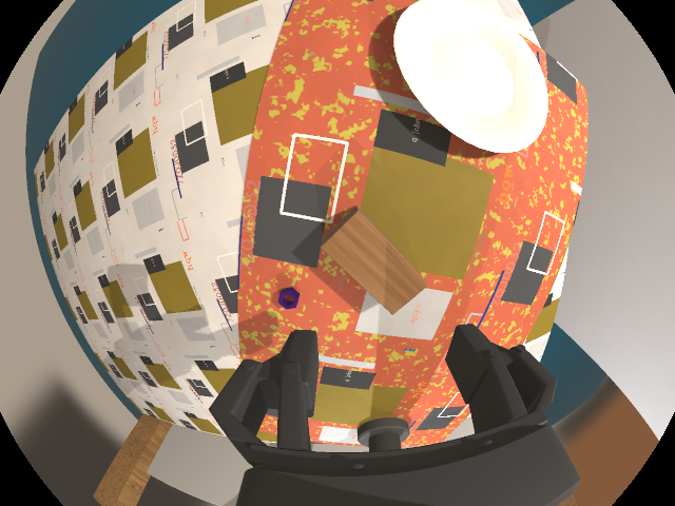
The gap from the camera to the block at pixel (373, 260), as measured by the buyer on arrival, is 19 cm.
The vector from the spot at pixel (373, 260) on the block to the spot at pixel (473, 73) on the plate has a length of 22 cm.
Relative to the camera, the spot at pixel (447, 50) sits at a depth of 15 cm.
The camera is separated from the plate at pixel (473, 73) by 15 cm.
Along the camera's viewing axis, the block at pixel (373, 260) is 19 cm out.
